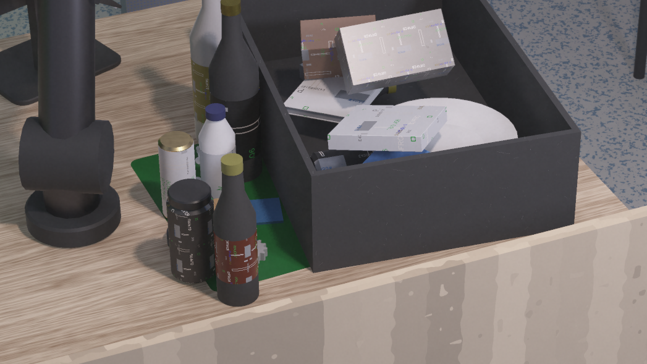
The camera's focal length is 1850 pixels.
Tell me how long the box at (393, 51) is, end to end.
0.17 metres.
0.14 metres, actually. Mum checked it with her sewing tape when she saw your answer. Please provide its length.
0.14 metres.
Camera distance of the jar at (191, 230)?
2.1 metres.
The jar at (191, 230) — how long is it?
0.12 metres.
